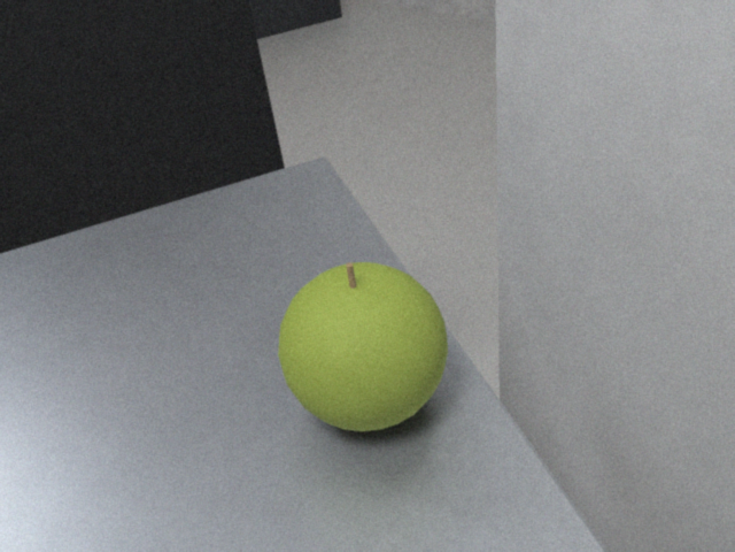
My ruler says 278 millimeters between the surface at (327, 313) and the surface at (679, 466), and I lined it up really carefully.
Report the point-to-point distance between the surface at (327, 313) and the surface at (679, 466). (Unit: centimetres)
27.8 cm
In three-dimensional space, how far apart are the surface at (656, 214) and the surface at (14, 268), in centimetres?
34.7 cm
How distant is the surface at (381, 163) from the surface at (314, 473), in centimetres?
182.4 cm
